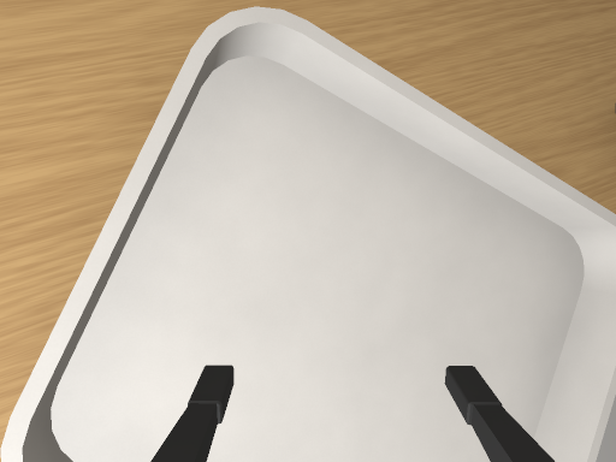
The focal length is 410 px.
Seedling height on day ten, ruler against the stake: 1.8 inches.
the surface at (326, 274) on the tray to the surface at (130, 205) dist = 4.2 inches
